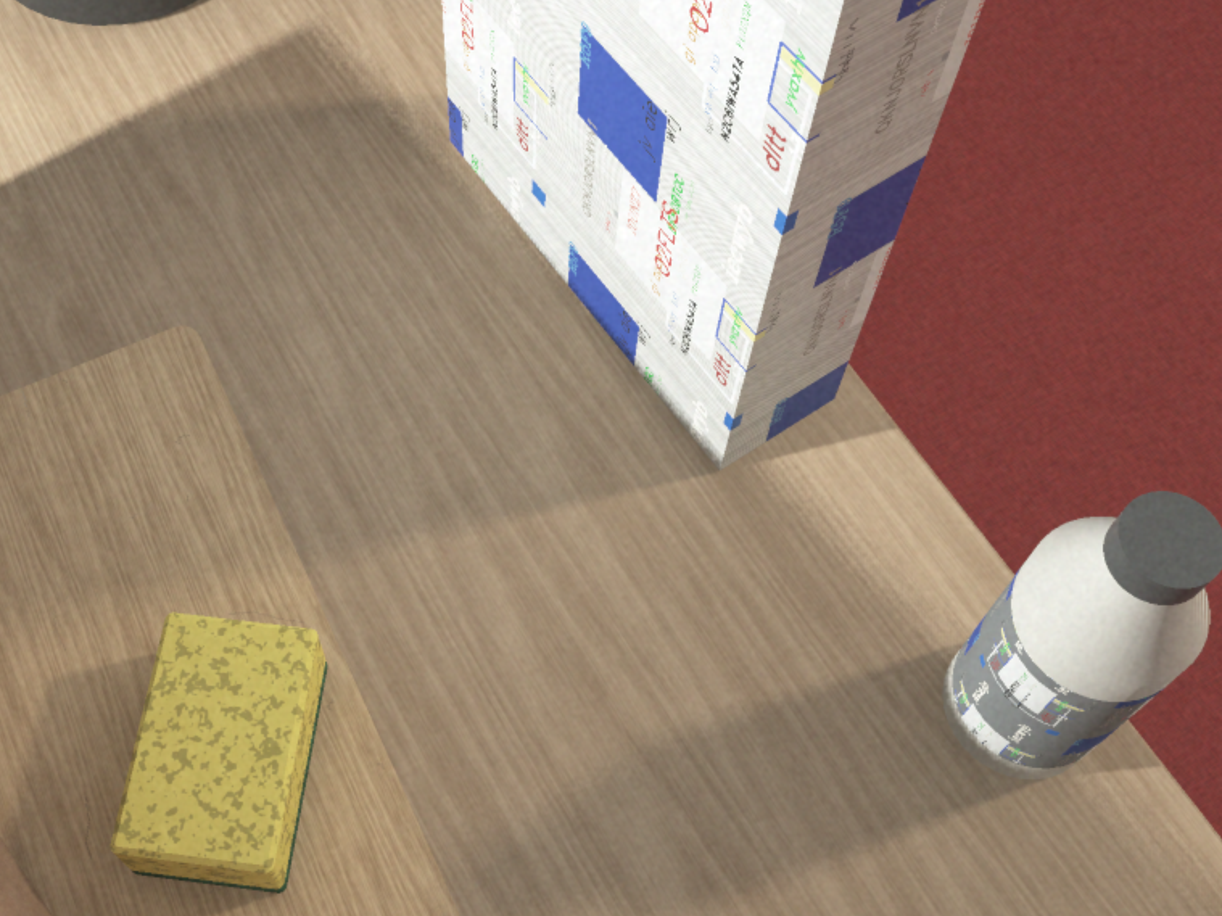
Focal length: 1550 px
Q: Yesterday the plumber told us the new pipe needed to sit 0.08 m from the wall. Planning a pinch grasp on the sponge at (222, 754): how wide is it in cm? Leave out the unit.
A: 6
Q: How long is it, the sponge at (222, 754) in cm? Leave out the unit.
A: 8.9
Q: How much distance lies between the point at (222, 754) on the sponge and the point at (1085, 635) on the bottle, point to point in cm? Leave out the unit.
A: 28.2
